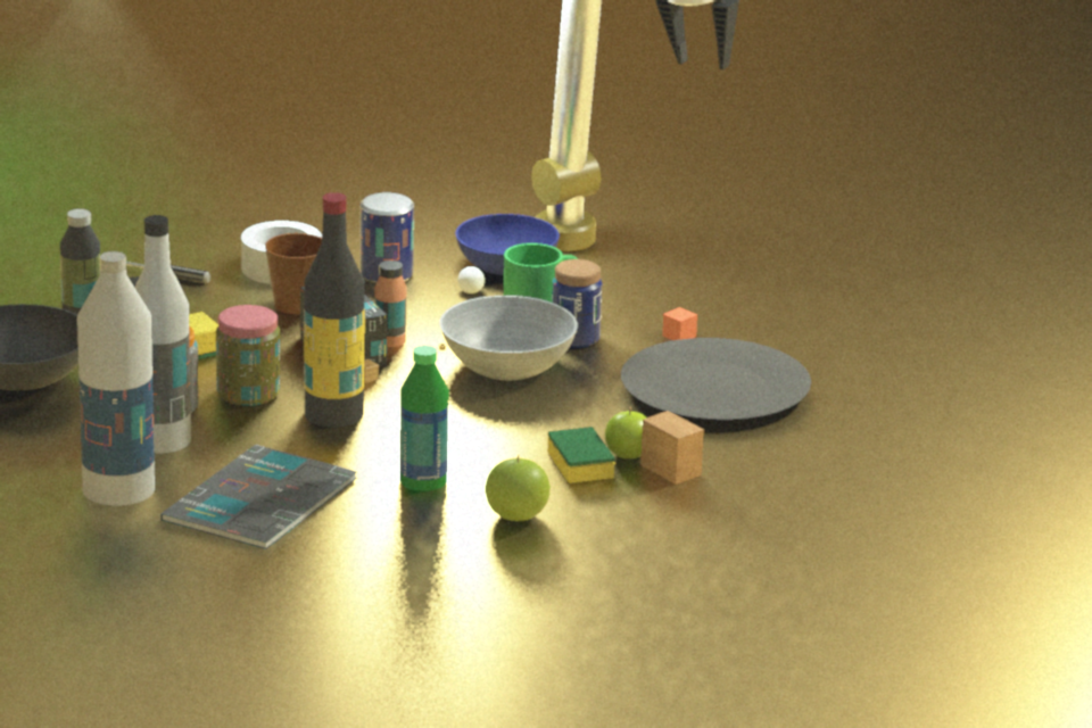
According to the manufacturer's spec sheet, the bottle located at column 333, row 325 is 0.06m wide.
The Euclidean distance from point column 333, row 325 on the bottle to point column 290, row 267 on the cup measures 0.28m.
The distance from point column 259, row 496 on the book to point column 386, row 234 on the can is 0.55m.
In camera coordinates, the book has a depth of 3.73m.
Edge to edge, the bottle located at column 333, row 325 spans 0.06m.
